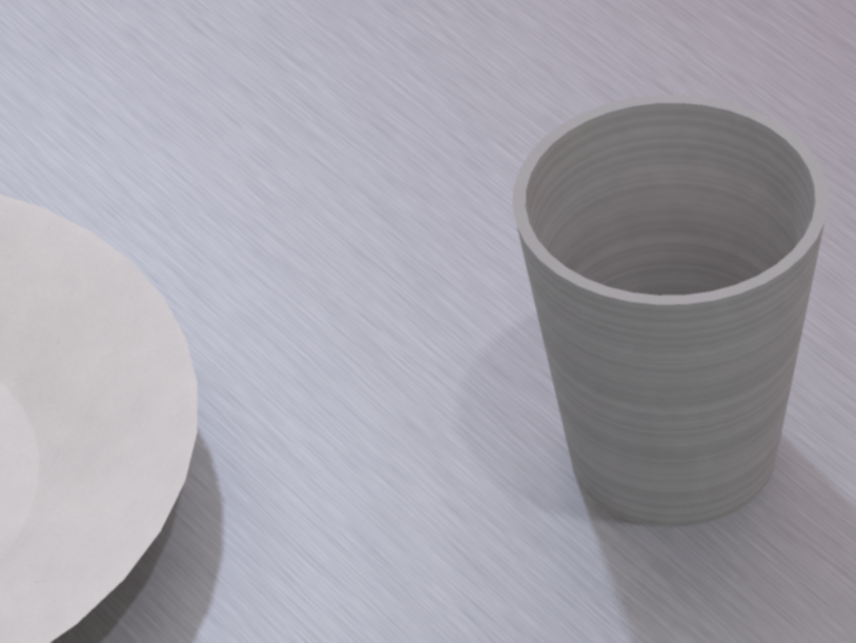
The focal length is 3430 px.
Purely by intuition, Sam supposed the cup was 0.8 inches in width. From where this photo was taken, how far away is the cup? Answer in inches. Approximately 30.9 inches.
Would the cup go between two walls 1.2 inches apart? Nope.
